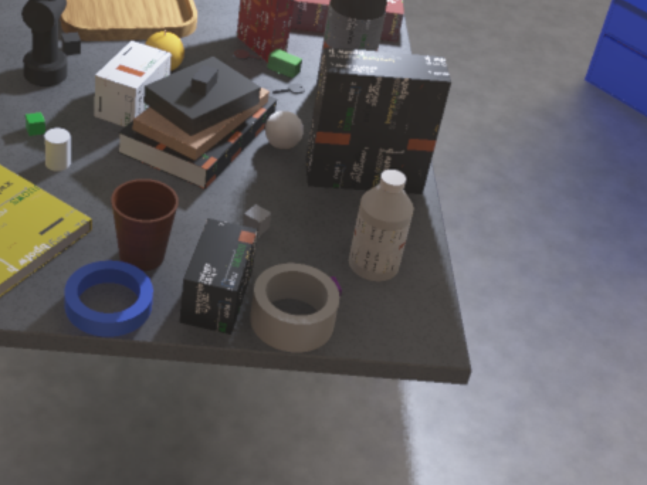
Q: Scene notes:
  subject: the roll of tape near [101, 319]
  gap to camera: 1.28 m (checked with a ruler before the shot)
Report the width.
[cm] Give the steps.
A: Distance = 128.0 cm (your figure)
Edge pixels: (64, 299), (151, 299)
Apparent size = 151 − 64 = 87 px
Focal length ≈ 1070 px
Physical size = distance × apparent size / focal length = 128.0 × 87 / 1070 = 10.4 cm
